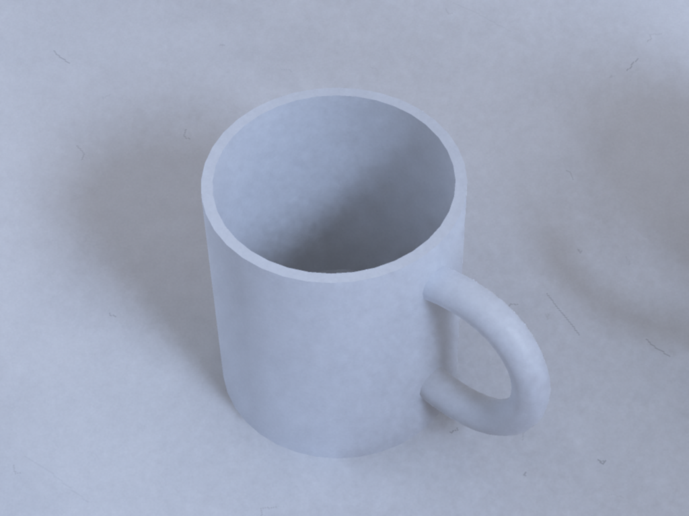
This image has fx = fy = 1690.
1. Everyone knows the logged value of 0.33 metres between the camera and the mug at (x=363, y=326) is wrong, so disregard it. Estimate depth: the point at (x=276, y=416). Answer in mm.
465 mm
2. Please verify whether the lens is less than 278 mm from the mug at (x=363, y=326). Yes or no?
No
